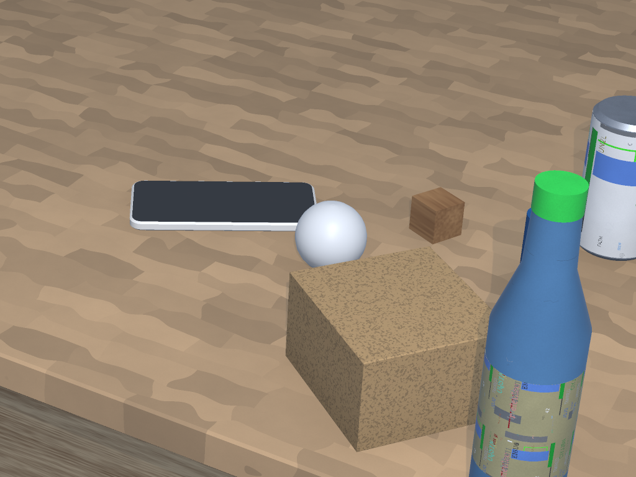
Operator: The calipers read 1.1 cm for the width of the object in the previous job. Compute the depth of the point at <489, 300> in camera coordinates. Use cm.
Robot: 115.2 cm
